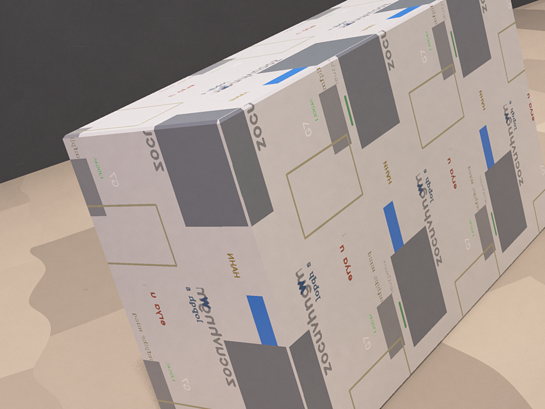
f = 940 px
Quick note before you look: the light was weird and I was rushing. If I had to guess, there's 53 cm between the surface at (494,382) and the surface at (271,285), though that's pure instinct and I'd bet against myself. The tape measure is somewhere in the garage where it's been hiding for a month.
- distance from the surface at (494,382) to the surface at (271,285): 8.1 cm
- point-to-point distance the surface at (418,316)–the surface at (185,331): 7.6 cm
